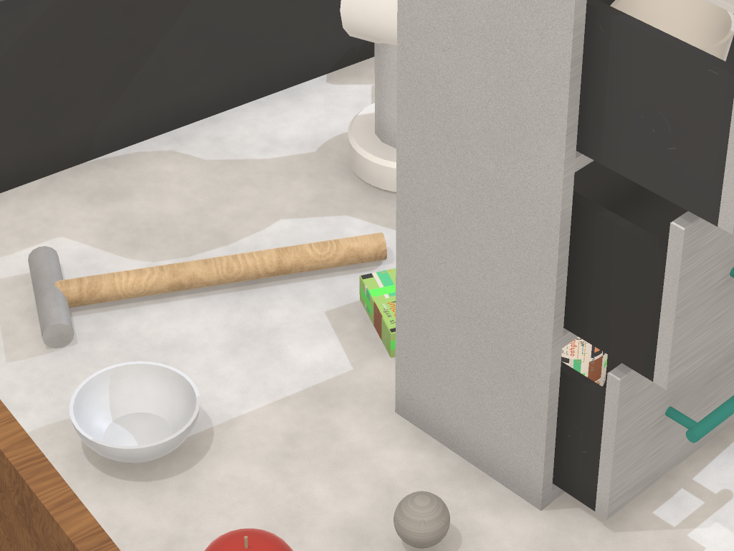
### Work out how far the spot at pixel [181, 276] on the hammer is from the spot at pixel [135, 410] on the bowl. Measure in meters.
roughly 0.16 m

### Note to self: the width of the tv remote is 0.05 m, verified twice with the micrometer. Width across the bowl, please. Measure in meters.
roughly 0.1 m

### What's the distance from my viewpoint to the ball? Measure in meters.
roughly 1.54 m

